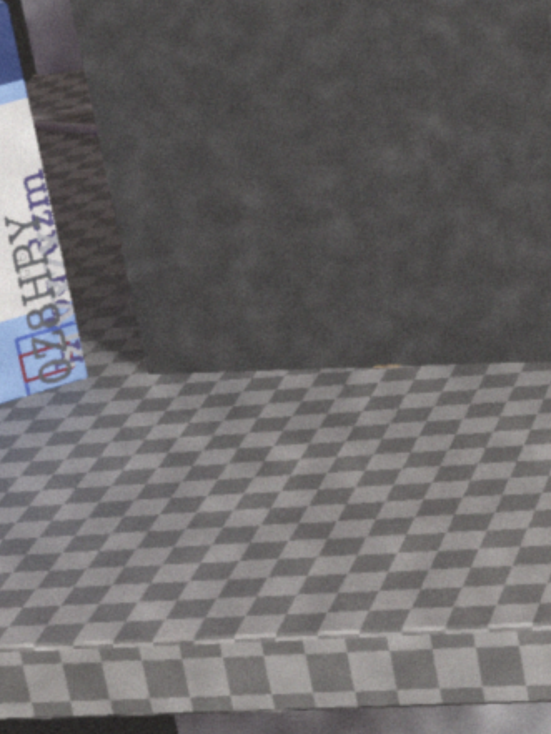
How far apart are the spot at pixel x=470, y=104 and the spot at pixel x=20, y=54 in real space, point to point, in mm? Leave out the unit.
3863
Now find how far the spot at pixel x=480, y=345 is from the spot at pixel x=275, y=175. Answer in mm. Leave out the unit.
107
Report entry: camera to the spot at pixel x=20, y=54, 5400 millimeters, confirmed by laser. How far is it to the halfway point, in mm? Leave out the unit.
2700
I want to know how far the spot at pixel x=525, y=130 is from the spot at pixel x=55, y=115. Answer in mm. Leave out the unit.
622
